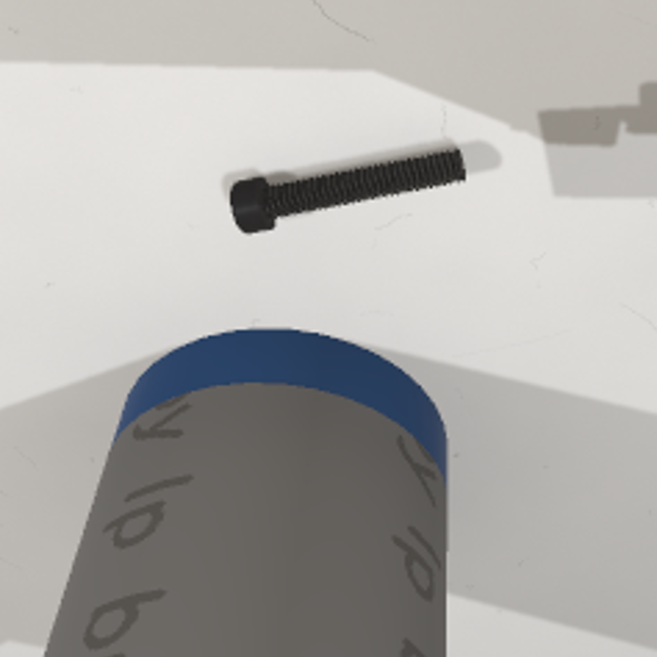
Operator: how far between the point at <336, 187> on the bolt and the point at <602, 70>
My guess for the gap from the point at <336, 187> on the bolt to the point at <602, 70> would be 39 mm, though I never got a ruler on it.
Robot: About 48 mm.
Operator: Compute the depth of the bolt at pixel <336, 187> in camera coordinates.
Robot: About 184 mm.
